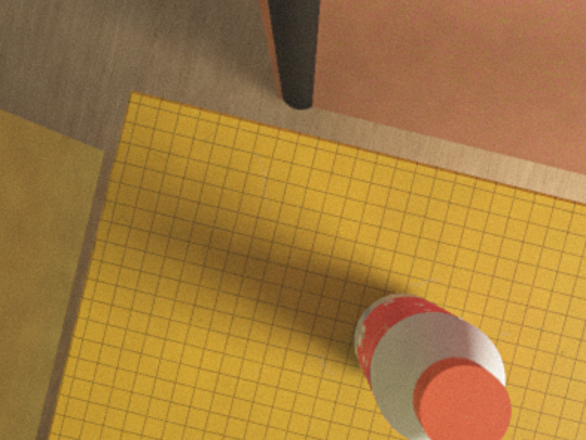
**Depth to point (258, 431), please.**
~31.1 cm.

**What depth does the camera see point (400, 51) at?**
~75.8 cm.

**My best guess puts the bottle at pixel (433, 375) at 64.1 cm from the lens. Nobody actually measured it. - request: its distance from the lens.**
~19.1 cm.

